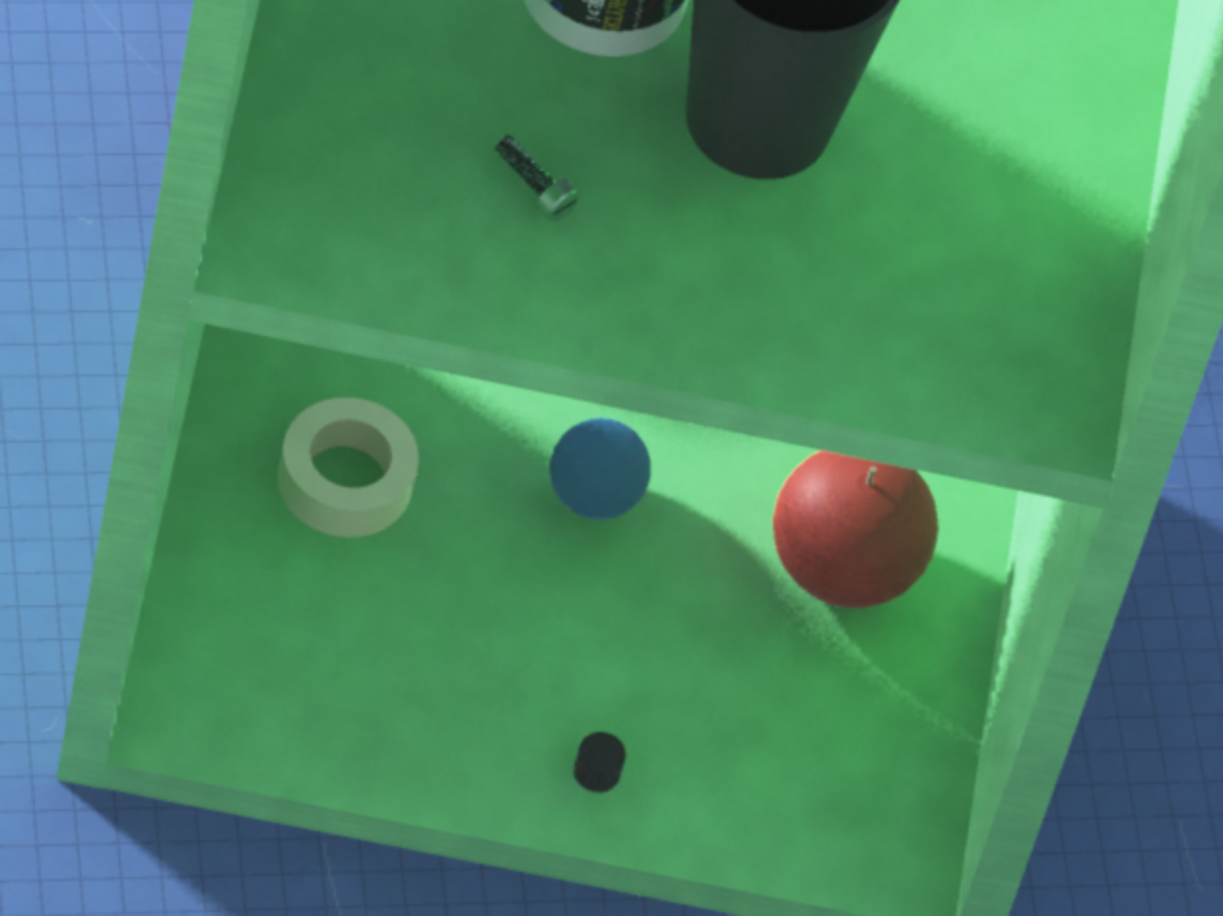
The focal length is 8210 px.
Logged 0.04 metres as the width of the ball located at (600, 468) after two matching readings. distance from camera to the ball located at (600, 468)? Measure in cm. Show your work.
Physical span ≈ 4.0 cm (from the question)
Edge pixels: (564, 432), (636, 504)
Span in pixels = √((636 - 564)² + (504 - 432)²) = 102 px
Depth = focal length · physical span / span in pixels = 8210 · 4.0 / 102 = 322.0 cm
